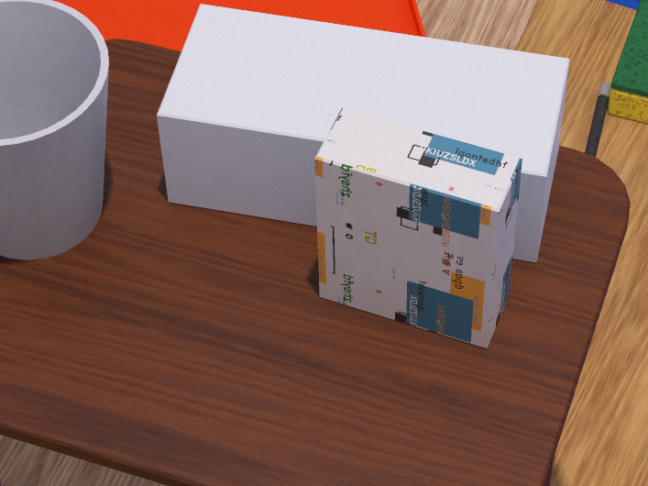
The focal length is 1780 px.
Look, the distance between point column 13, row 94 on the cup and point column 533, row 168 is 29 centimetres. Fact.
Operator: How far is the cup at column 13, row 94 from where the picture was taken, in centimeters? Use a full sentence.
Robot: The cup at column 13, row 94 sits 97.9 centimetres from the camera.
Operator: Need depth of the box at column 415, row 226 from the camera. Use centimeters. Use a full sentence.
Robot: The box at column 415, row 226 sits 87.1 centimetres from the camera.
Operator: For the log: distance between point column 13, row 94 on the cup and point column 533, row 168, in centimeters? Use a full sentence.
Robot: Point column 13, row 94 on the cup and point column 533, row 168 are 29 centimetres apart.
